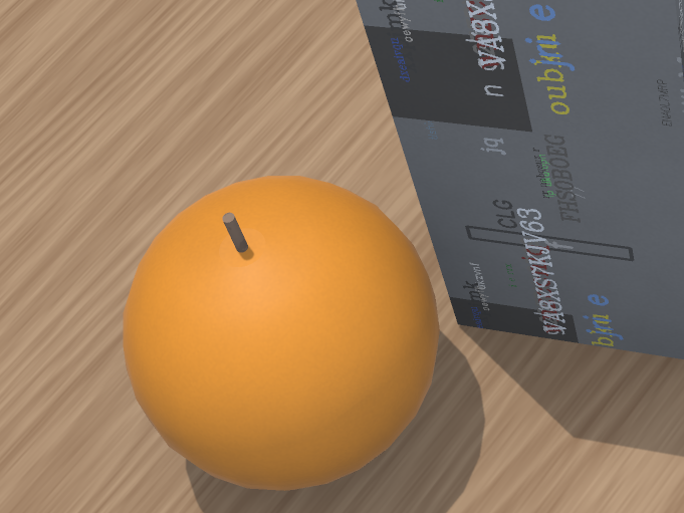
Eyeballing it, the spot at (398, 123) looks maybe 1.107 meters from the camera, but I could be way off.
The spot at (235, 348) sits 0.337 meters from the camera.
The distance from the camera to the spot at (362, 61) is 0.454 meters.
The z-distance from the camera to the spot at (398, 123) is 0.339 meters.
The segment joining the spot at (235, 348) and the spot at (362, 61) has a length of 0.139 meters.
